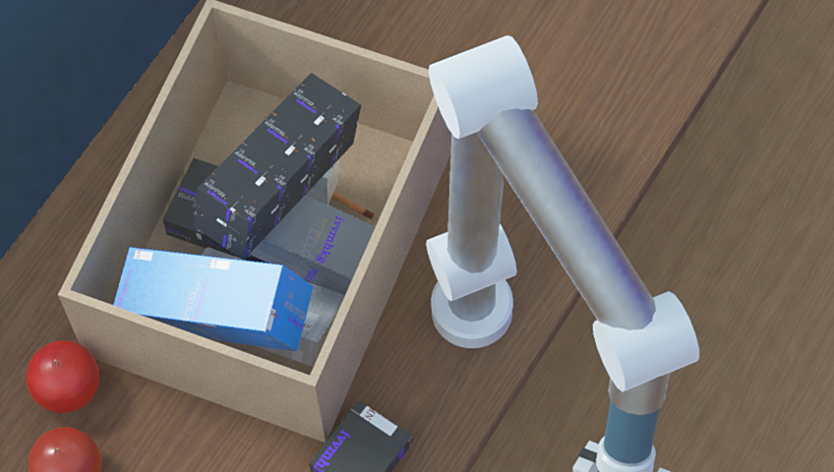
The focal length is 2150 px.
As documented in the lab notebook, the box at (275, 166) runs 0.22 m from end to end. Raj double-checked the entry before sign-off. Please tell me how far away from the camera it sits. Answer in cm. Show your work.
Actual span ≈ 22.0 cm (from the question)
Opposite edges: (208, 236), (343, 94)
Span in the image = sqrt((343 - 208)^2 + (236 - 94)^2) = 196 px
Depth = focal length * actual span / span in the image = 2150 * 22.0 / 196 = 241.3 cm
